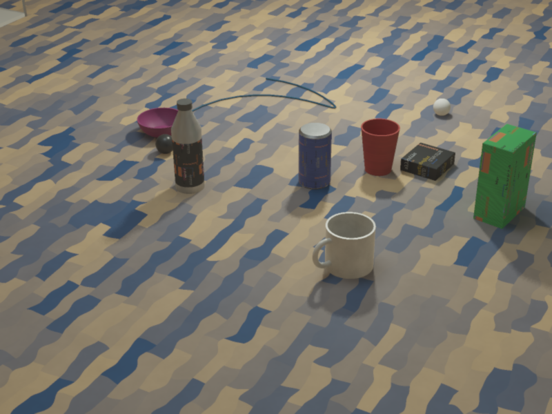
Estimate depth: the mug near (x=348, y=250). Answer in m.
Somewhere near 1.55 m.
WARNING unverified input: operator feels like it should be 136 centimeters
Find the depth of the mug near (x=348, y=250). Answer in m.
The depth is 1.55 m.
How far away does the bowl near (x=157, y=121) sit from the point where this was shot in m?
About 2.08 m from the camera.
